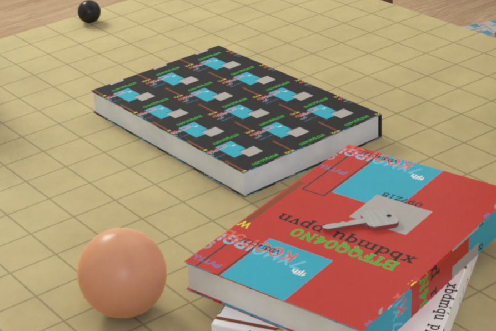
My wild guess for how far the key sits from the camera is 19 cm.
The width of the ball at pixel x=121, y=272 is 6 cm.
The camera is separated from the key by 89 cm.
